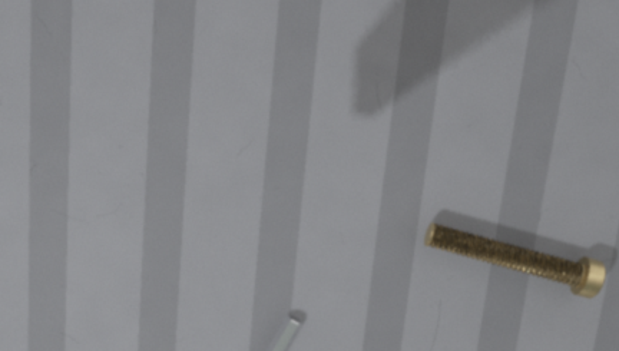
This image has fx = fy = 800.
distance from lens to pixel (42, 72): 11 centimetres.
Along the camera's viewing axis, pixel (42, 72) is 11 centimetres out.
